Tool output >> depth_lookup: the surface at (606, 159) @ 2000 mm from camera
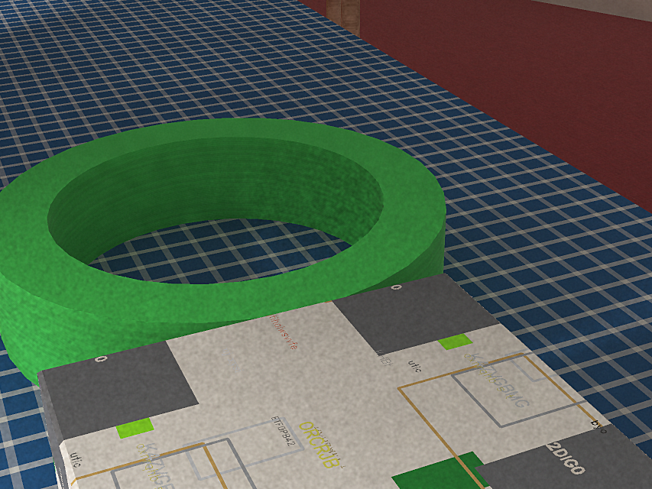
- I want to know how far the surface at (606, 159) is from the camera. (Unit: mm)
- 2000 mm
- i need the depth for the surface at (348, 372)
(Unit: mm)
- 176 mm
